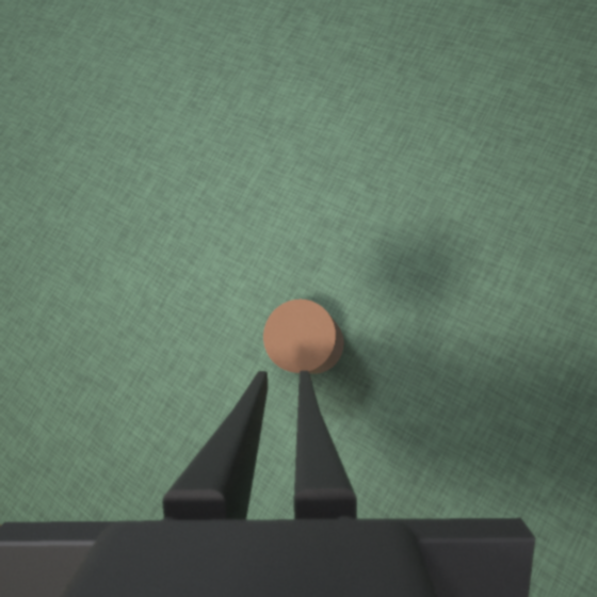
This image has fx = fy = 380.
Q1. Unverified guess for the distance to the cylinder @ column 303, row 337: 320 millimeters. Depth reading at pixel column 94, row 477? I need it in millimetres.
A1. Pixel column 94, row 477 sits about 302 millimeters away.

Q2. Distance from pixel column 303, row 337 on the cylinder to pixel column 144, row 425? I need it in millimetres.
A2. Estimated: 160 millimeters.

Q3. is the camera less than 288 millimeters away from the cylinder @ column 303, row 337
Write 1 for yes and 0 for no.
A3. 1

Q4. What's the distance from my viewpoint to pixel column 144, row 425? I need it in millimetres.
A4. 302 millimeters.

